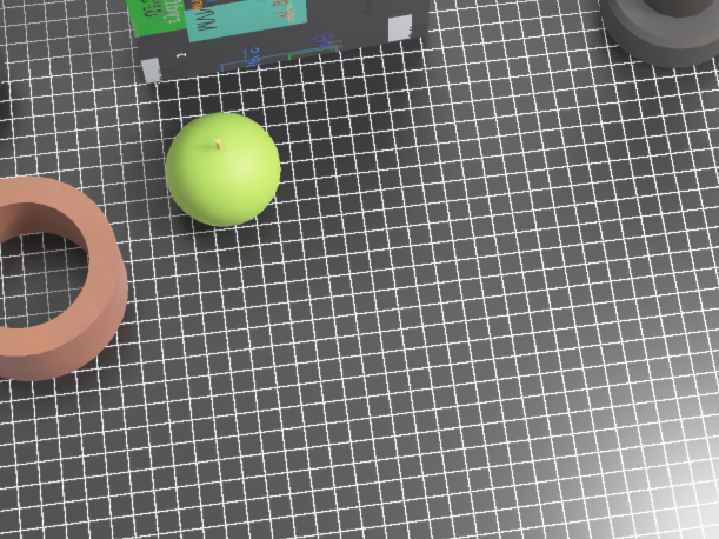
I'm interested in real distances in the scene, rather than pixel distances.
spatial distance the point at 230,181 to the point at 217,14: 10 centimeters
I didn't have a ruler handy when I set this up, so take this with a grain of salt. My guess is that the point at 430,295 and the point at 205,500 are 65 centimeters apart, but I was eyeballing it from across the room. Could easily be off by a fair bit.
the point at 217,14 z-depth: 117 centimeters
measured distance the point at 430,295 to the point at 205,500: 18 centimeters
